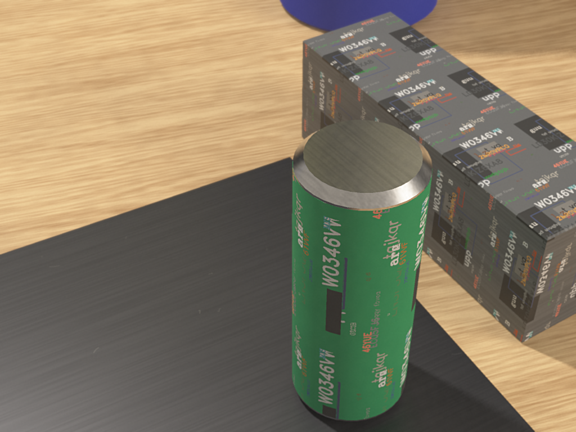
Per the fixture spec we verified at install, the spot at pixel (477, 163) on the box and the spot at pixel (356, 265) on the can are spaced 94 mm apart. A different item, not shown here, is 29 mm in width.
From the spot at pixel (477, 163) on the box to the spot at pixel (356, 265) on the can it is 94 mm.
